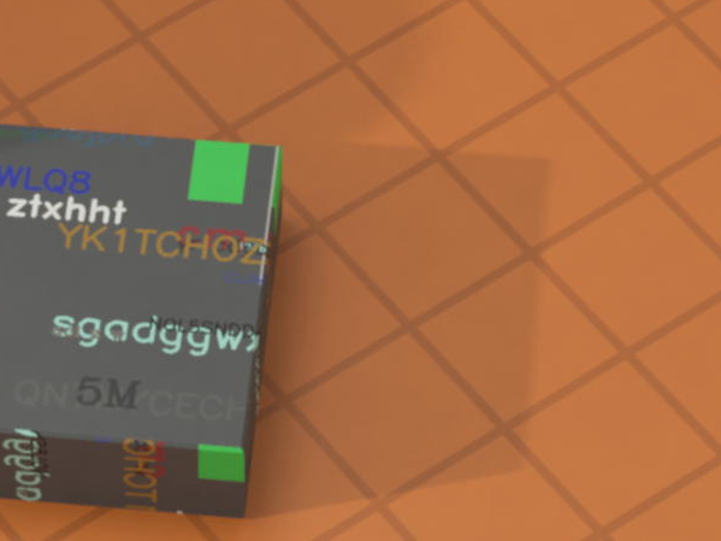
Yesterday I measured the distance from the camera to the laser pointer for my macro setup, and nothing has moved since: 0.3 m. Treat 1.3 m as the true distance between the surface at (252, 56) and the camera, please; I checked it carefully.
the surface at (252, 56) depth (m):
1.3
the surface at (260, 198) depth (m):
1.2
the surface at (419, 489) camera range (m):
1.2
